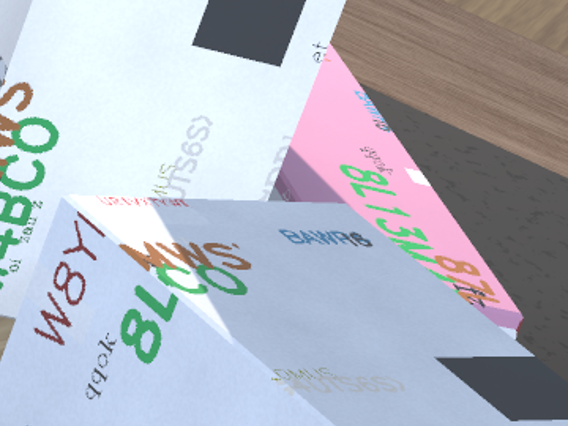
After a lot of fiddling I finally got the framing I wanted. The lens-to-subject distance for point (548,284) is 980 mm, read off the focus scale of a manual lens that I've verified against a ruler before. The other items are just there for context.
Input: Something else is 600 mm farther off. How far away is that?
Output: 1580 mm
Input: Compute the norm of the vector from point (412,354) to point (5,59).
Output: About 144 mm
